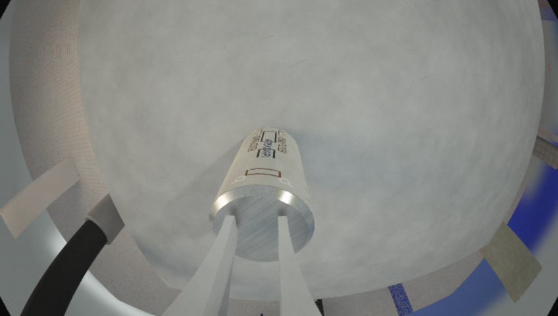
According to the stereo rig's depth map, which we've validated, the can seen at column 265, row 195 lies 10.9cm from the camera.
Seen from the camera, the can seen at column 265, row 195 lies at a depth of 10.9cm.
